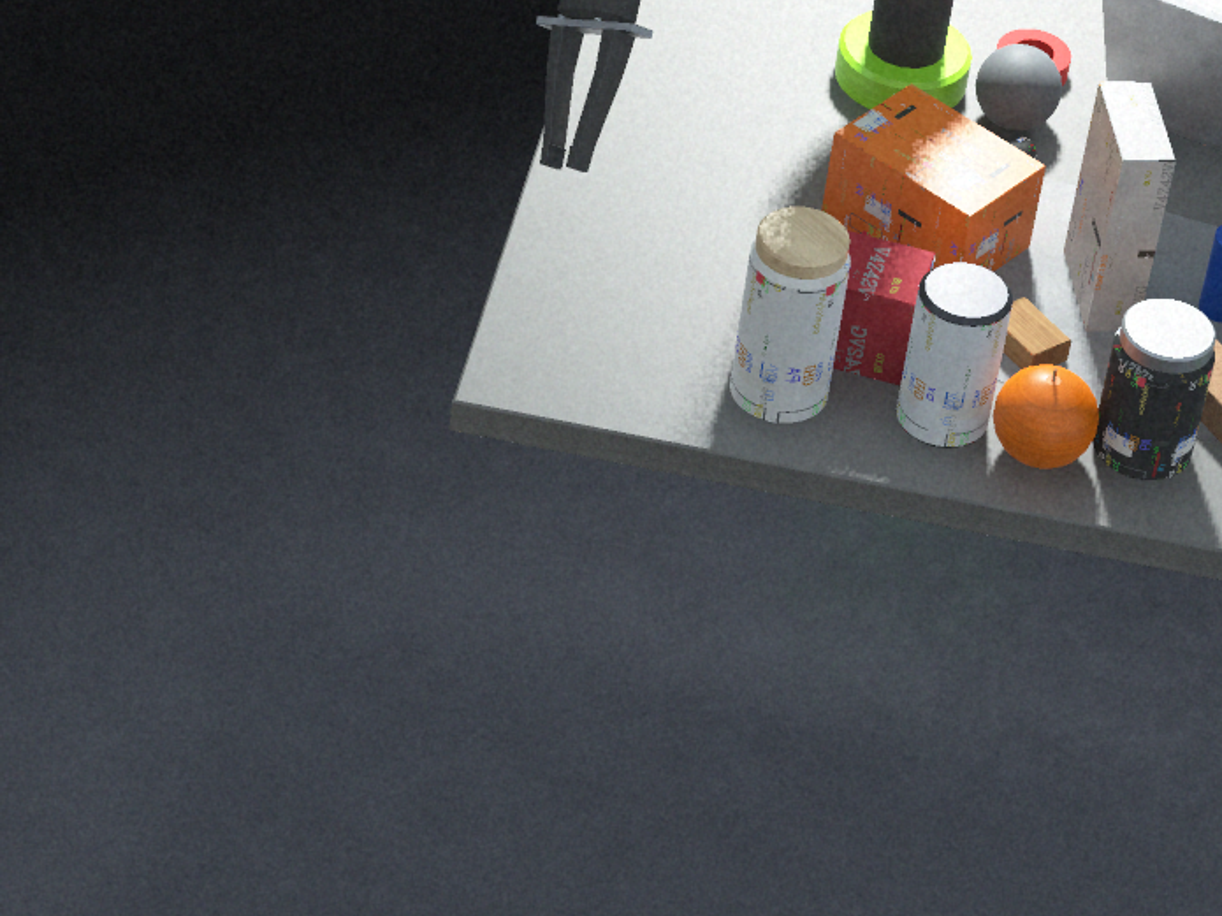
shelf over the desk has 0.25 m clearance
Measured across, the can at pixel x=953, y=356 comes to 0.07 m.
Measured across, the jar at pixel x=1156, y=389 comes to 0.07 m.
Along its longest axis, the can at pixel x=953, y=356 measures 0.13 m.
